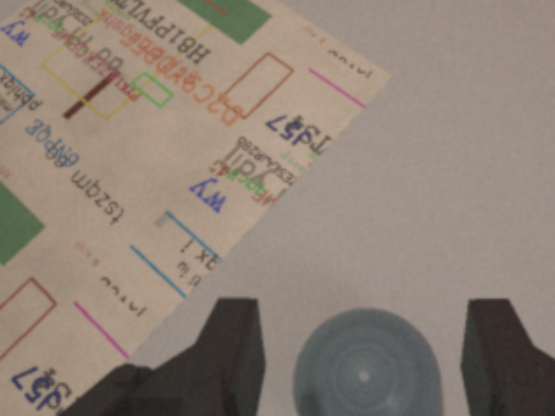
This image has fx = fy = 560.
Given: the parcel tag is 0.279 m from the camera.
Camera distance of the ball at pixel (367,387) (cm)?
18.7
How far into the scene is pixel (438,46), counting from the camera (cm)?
29.7
